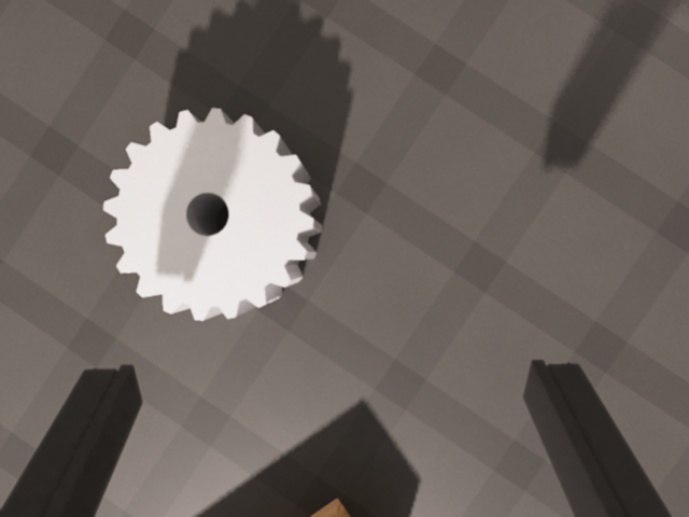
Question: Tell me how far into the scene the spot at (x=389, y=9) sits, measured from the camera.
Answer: 12.8 cm.

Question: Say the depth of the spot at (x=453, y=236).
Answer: Depth: 12.8 cm.

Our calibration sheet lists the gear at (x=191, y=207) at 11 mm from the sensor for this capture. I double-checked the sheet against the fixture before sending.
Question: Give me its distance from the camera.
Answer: 11 mm can't be right. It looks like about 11 cm.

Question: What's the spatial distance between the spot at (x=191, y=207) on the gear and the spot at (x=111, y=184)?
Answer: roughly 3.4 cm

